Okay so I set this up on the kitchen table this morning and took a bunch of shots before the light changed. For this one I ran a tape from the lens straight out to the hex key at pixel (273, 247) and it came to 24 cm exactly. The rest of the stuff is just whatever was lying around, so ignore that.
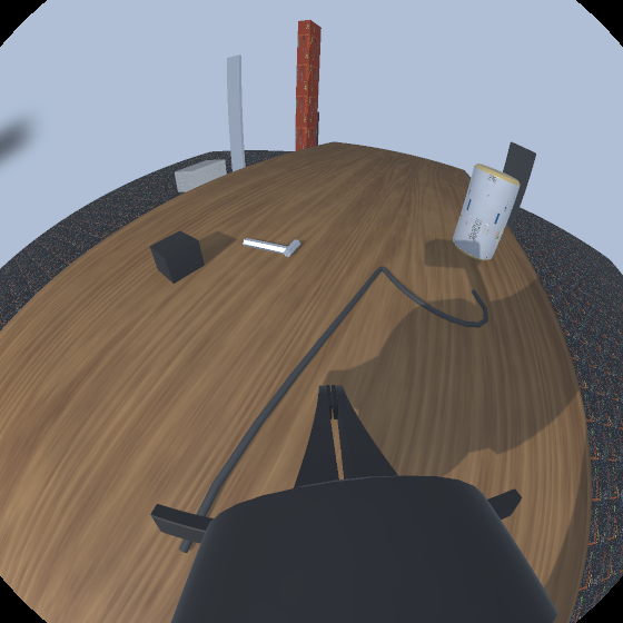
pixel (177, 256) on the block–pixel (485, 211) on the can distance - 31 cm
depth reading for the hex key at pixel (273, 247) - 24 cm
